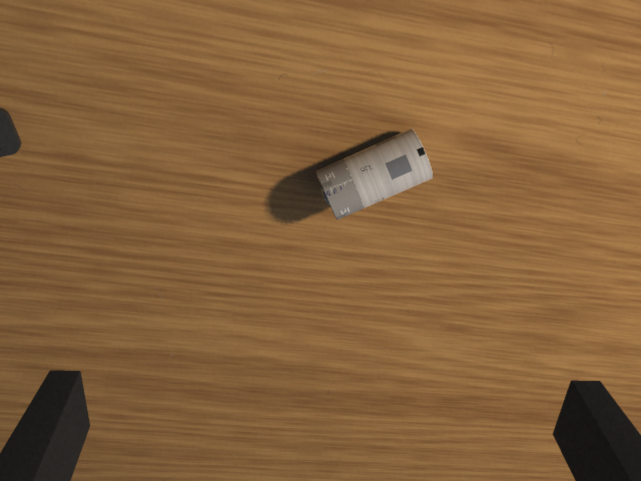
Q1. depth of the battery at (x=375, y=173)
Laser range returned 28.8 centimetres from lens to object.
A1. 28.8 centimetres

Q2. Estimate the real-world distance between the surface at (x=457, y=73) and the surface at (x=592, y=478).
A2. Around 22.5 centimetres

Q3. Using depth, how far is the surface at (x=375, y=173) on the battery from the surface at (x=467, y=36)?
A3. Around 7.5 centimetres

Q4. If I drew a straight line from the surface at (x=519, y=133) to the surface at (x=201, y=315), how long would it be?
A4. Around 19.3 centimetres

